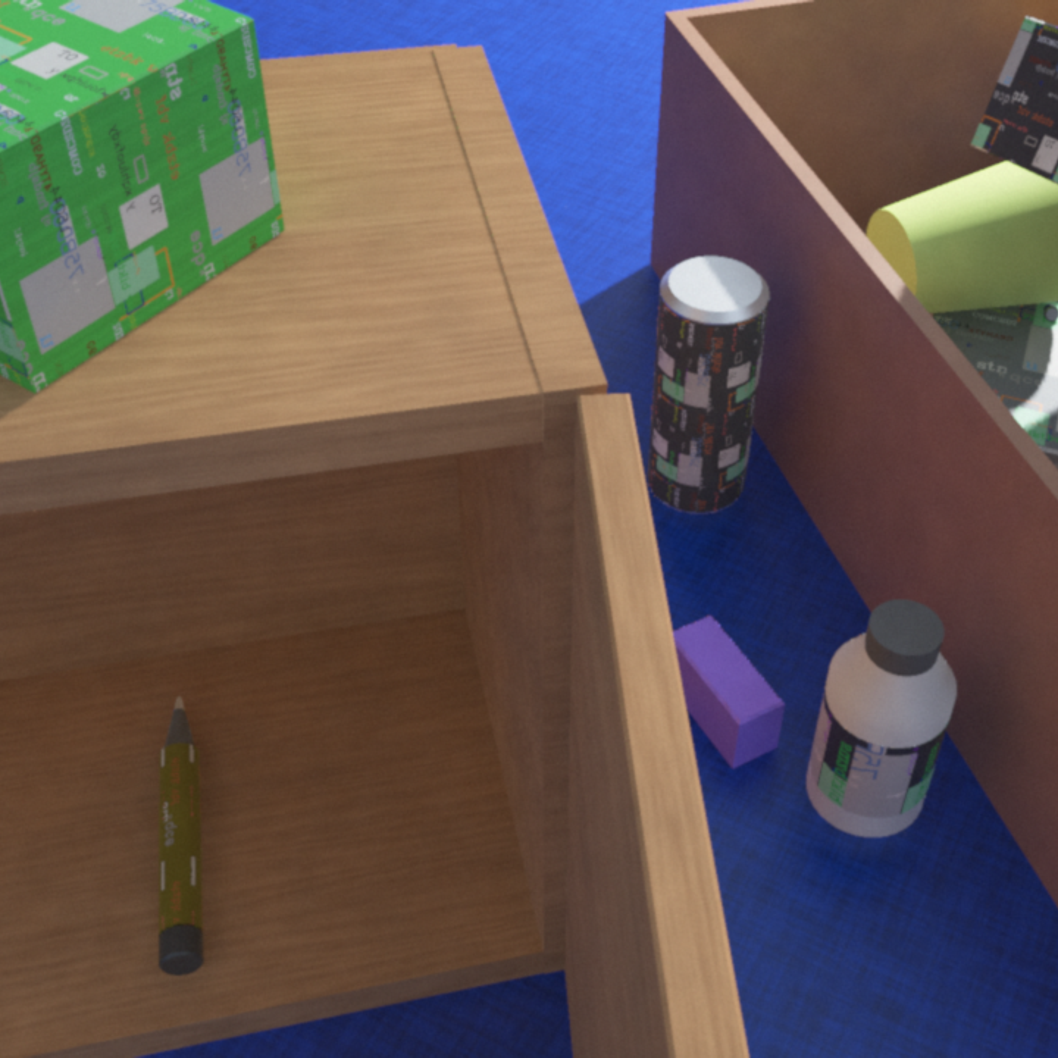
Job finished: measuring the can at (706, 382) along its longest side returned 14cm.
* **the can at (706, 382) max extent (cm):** 14
